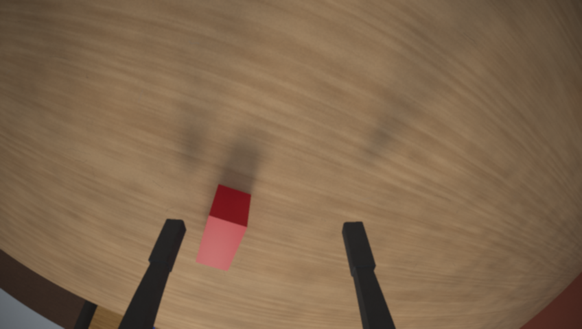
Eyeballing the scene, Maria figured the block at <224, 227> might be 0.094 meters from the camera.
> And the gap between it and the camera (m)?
~0.11 meters.
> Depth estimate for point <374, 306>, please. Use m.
~0.079 meters.
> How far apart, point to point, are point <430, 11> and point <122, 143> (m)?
~0.153 meters.
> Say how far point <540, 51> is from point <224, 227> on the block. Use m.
~0.192 meters.
